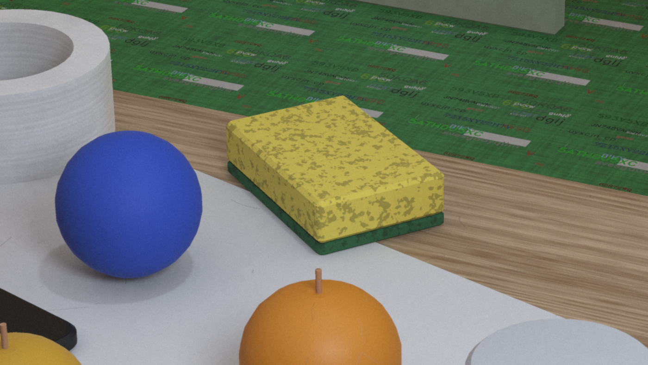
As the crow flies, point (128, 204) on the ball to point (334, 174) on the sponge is 11 centimeters.
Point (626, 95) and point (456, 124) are 22 centimeters apart.
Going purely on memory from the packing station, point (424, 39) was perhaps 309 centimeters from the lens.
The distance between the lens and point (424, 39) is 286 centimeters.
